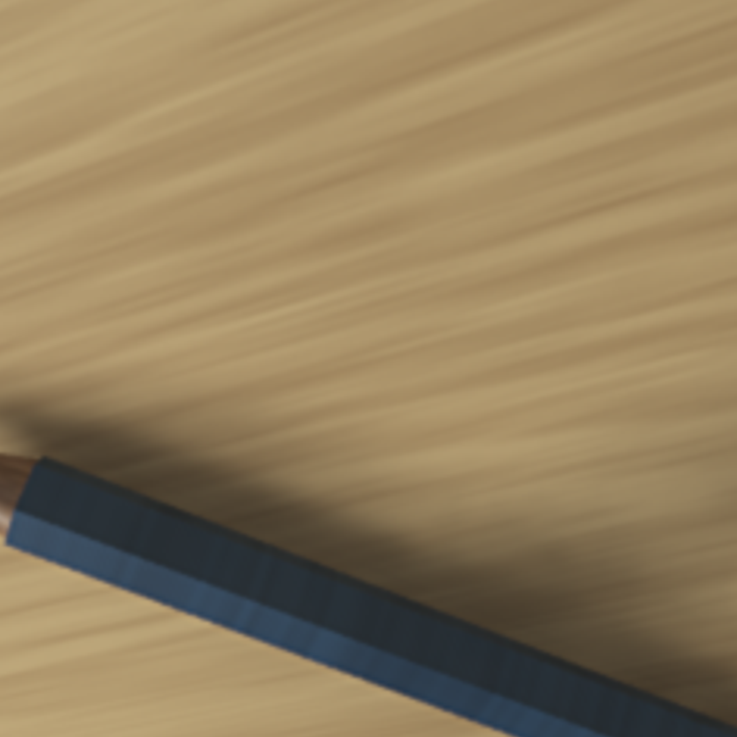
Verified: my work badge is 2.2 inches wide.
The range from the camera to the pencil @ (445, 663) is 5 inches.
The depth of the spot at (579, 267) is 4.4 inches.
